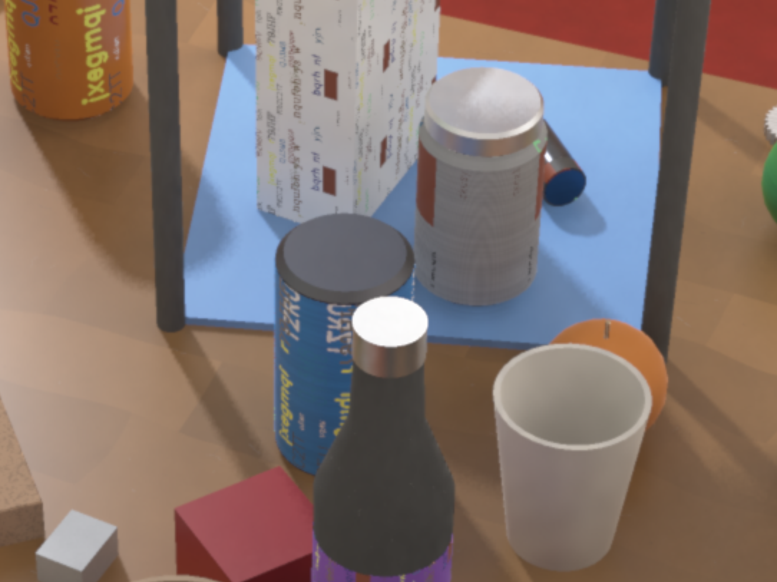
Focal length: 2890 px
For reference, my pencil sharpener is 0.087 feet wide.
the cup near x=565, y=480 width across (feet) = 0.2
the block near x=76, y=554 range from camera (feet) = 4.5
